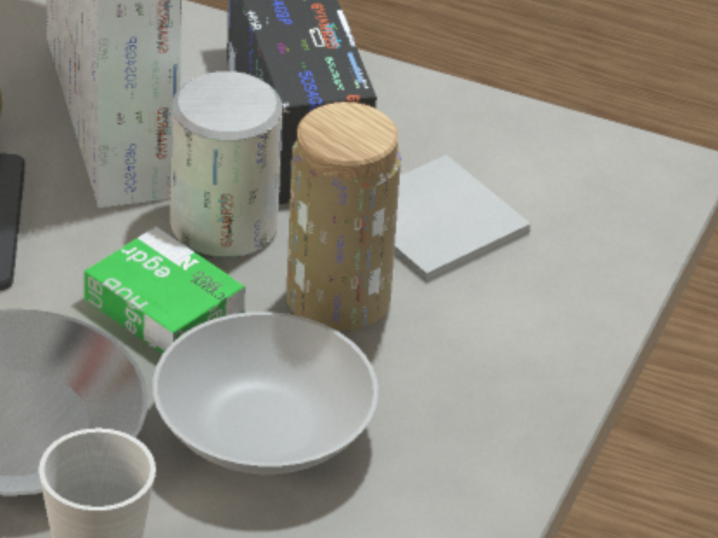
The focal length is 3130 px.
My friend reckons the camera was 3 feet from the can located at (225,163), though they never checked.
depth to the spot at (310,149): 7 feet
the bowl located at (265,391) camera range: 7 feet
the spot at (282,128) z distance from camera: 7 feet
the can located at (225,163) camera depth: 7 feet
